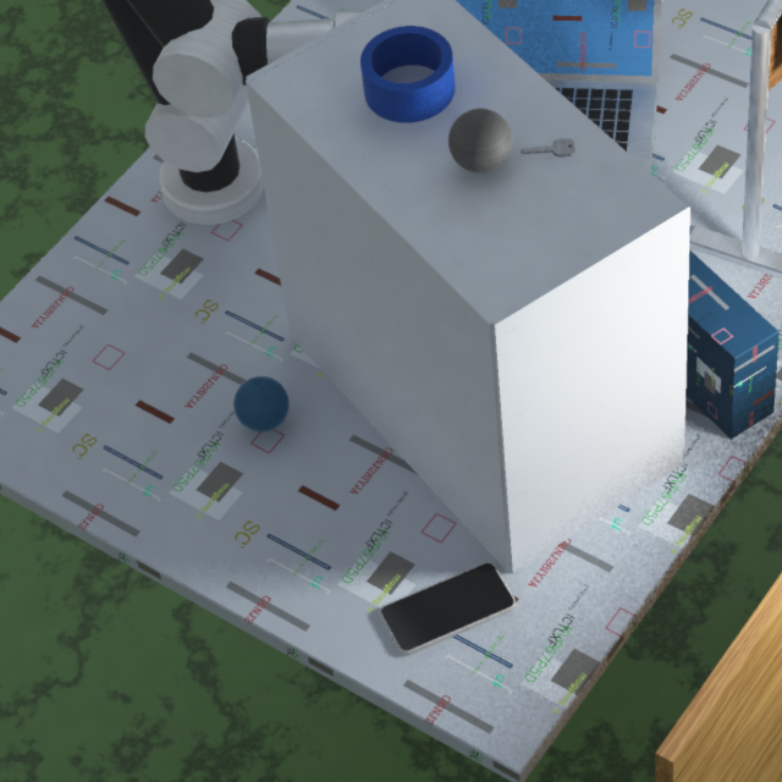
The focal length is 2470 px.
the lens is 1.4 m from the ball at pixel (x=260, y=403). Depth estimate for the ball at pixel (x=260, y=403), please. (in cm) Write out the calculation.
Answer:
Depth = 140.0 cm, as given
Answer: 140.0 cm
